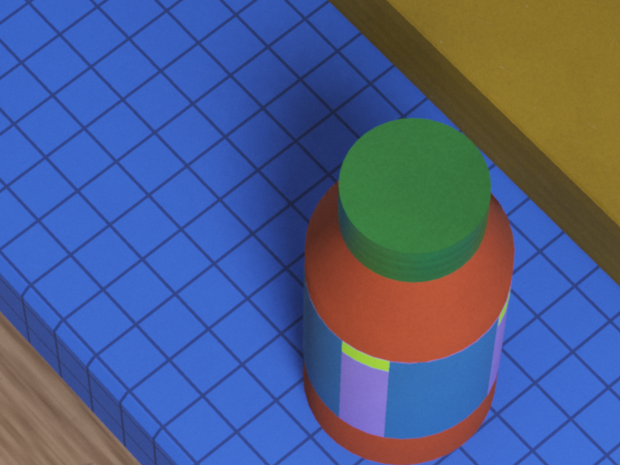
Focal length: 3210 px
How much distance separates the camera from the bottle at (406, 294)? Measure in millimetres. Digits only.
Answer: 638
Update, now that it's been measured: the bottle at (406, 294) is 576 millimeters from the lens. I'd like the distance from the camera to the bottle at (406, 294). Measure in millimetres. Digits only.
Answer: 576
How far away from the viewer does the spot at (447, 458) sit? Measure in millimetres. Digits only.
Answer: 635
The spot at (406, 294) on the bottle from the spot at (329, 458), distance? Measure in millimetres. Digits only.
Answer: 69
